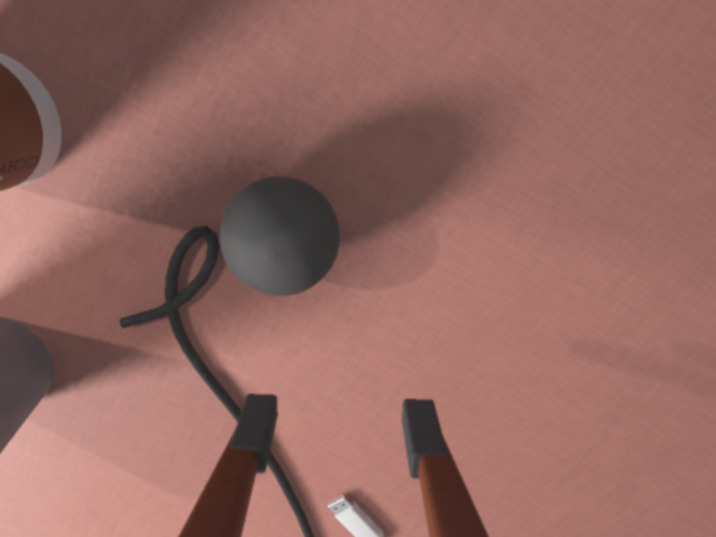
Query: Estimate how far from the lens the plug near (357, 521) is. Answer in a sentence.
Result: Its depth is about 31.4 cm.
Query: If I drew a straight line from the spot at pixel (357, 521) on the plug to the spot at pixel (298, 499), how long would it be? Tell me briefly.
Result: About 4.3 cm apart.
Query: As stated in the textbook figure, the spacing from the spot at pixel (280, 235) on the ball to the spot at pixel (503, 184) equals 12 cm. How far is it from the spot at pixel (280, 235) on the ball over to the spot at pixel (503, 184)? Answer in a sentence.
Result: I'll go with the given 12 cm.
